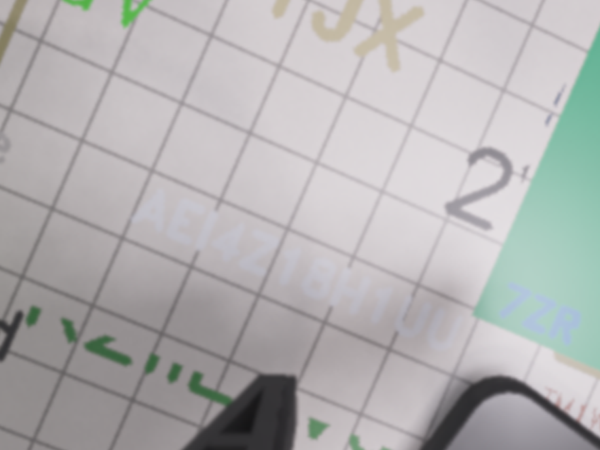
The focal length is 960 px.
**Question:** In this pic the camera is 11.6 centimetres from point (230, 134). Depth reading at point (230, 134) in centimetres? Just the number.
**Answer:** 11.6

